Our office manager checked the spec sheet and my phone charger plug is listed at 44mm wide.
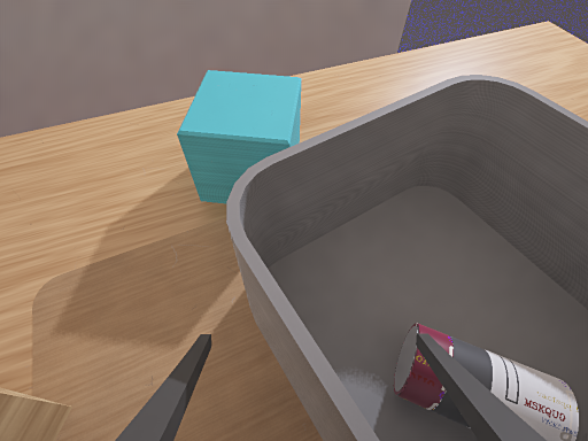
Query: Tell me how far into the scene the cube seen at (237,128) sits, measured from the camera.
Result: Roughly 176mm
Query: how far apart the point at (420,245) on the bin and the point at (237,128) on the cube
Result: Roughly 130mm
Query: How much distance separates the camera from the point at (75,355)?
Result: Roughly 167mm
